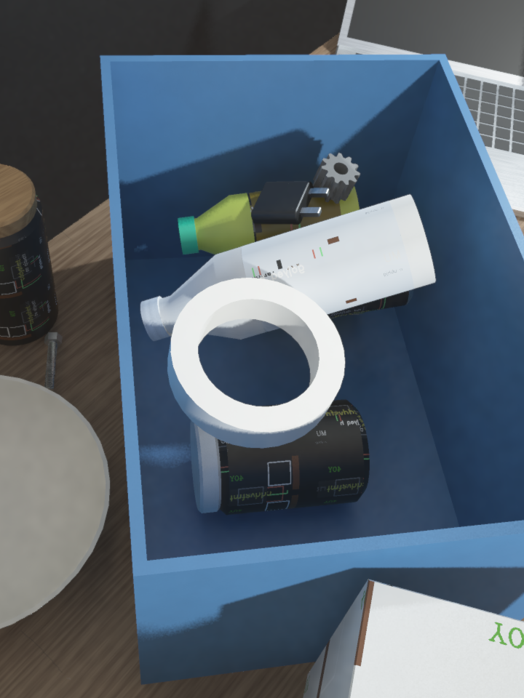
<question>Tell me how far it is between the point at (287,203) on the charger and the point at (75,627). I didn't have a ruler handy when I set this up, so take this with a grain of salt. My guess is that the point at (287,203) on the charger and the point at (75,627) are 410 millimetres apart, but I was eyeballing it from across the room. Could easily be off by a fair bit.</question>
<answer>Around 343 millimetres</answer>
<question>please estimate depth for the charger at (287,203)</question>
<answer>Around 622 millimetres</answer>
